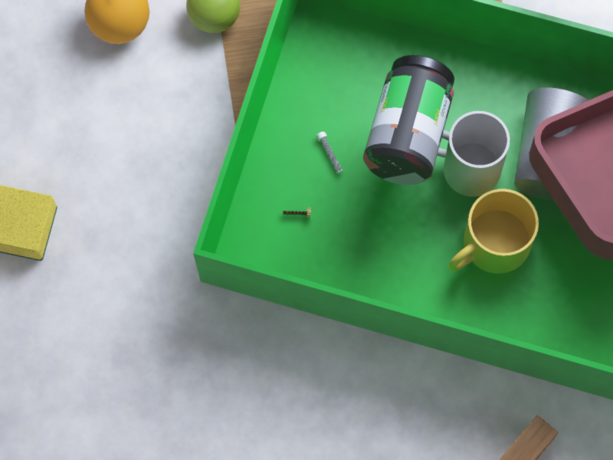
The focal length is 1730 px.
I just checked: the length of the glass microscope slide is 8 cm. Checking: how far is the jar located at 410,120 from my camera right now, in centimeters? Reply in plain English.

Looks like 197 cm.

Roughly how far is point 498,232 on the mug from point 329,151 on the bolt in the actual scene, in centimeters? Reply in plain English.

Somewhere around 23 cm.

